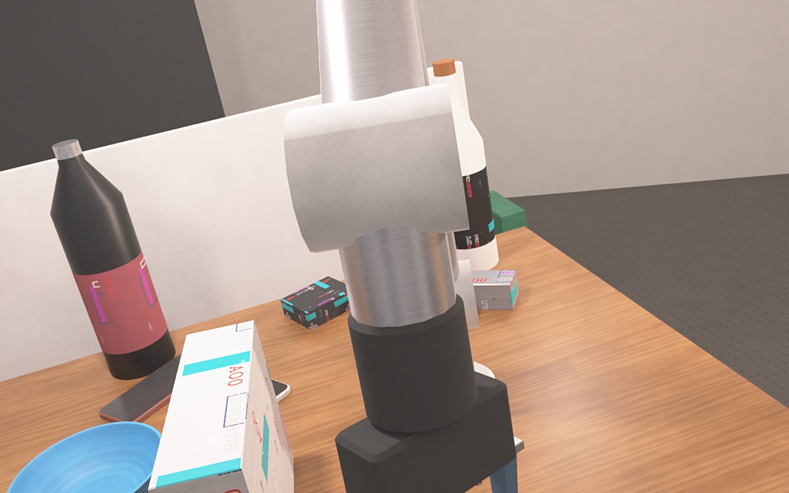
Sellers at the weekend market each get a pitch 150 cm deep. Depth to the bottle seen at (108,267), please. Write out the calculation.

Physical span: about 31.6 cm
Opposite edges: (62, 141), (150, 373)
Apparent span = sqrt((150 - 62)^2 + (373 - 141)^2) = 248 px
Focal length: about 770 px
Distance = focal length * physical span / apparent span = 770 * 31.6 / 248 = 98.1 cm
